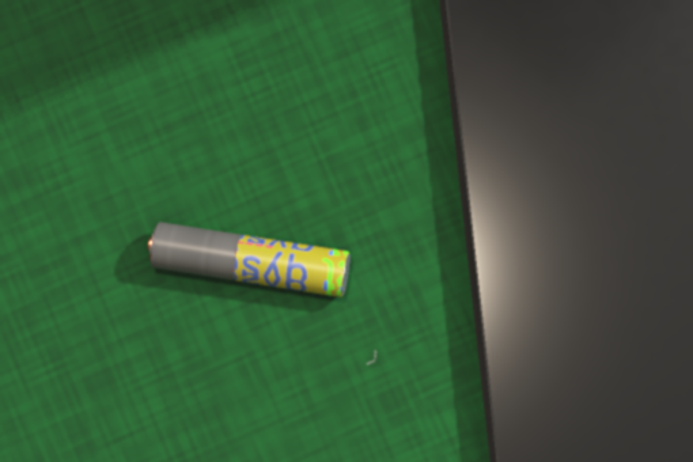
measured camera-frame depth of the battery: 541 millimeters
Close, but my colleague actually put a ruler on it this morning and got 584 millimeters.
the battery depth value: 584 millimeters
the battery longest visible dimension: 49 millimeters
